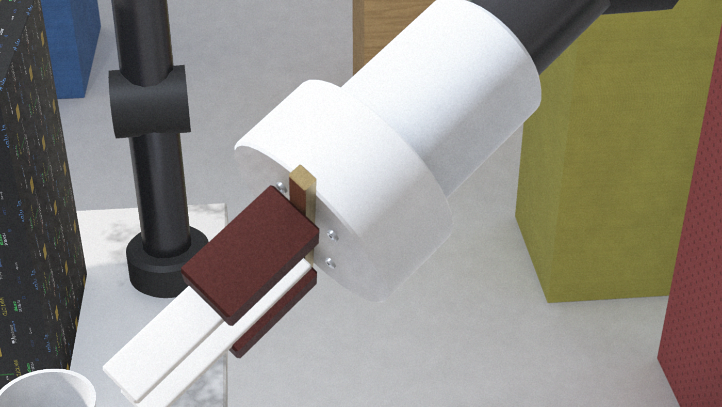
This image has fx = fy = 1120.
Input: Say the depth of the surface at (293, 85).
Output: The depth is 3.059 m.
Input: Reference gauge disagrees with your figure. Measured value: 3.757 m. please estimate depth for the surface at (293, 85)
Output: The stated value is 3.757 m.
